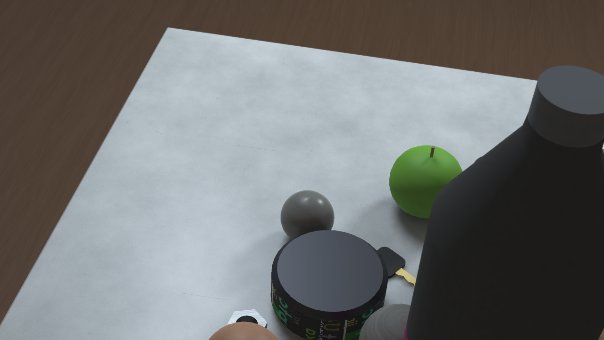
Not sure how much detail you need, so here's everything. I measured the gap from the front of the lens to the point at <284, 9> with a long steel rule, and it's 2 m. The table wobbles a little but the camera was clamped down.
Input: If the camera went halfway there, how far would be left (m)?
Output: 1 m
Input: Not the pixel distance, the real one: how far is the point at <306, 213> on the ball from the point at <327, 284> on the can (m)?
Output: 0.067 m
